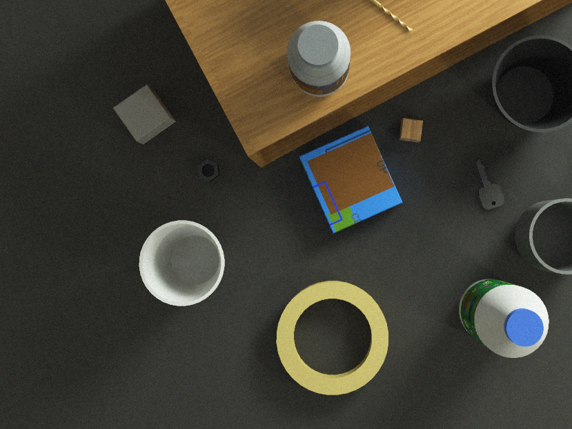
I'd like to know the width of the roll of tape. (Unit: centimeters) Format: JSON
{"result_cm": 10.7}
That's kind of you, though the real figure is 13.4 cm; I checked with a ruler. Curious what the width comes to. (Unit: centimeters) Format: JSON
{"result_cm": 13.4}
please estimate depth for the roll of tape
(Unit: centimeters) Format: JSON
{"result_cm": 131}
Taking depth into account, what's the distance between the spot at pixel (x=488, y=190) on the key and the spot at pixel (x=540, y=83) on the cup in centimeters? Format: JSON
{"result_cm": 14.9}
